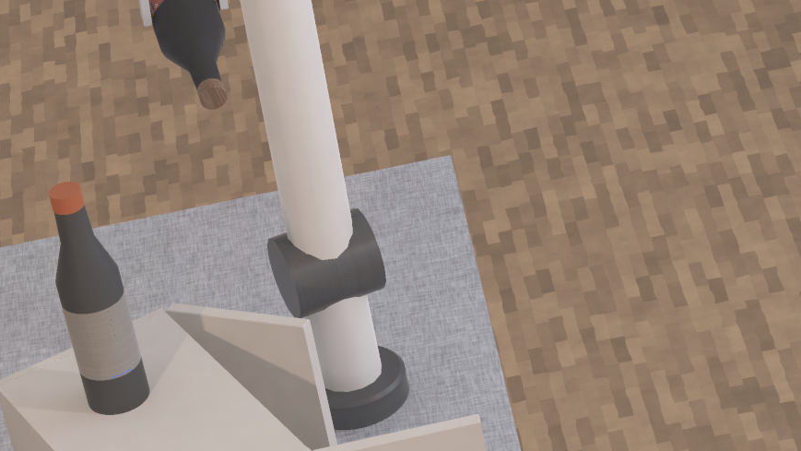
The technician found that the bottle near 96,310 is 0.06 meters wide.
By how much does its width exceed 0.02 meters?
0.04 meters.
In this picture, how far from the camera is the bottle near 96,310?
3.15 meters.
